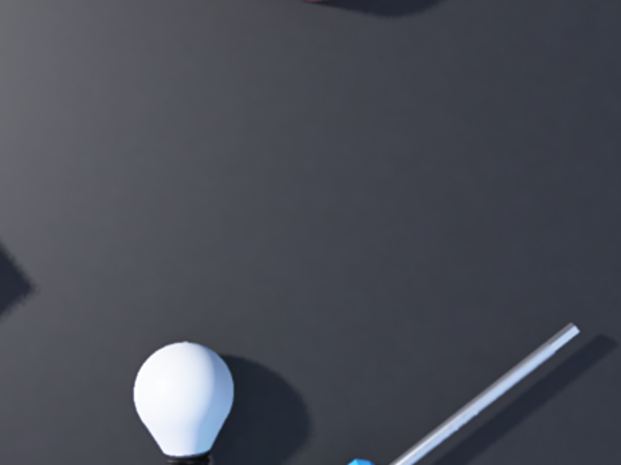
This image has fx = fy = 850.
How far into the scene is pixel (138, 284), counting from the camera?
27.4 centimeters.

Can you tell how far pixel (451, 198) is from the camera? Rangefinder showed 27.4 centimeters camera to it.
27.4 centimeters from the camera.

